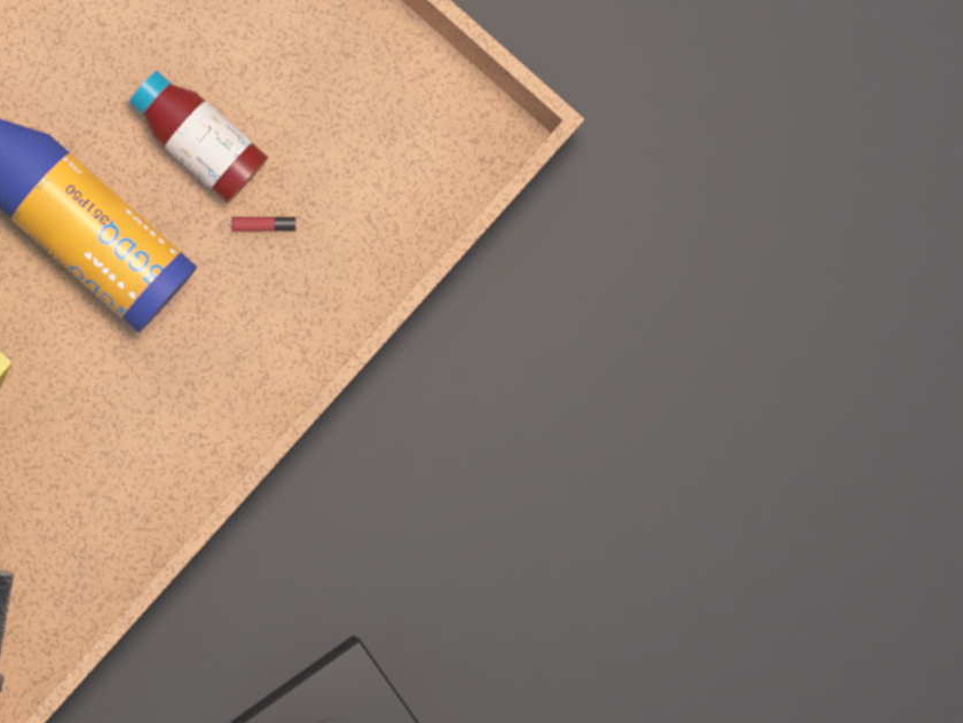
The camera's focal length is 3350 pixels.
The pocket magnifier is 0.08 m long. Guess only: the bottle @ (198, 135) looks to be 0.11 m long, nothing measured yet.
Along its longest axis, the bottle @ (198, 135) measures 0.1 m.
